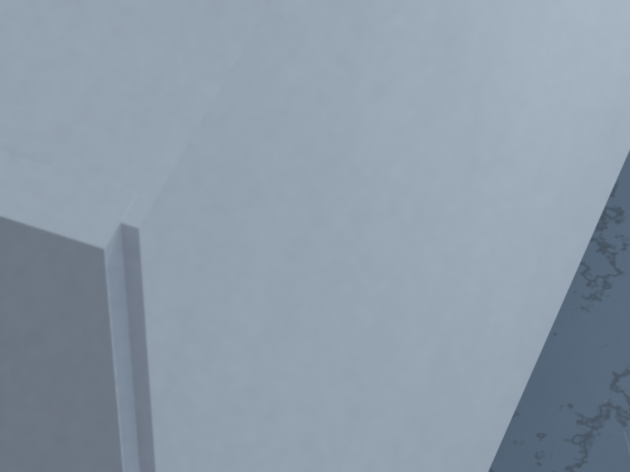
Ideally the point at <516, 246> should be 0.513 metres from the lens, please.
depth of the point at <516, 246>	0.863 metres.
